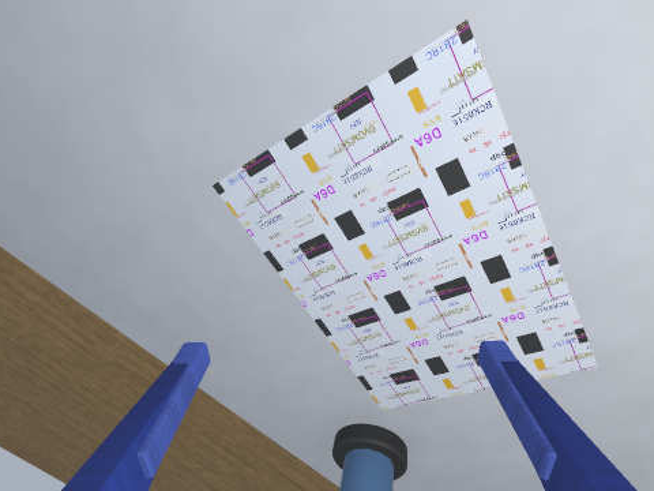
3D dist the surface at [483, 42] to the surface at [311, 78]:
105mm
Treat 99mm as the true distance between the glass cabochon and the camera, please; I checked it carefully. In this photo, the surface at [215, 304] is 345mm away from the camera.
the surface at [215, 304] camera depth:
345mm
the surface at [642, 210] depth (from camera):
216mm
